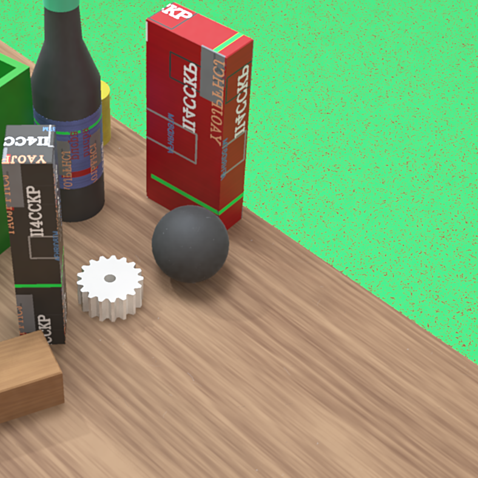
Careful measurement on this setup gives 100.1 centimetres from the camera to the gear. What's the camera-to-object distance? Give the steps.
Distance from the camera = 100.1 cm, as given
No estimate is needed, so the answer is 100.1 cm.
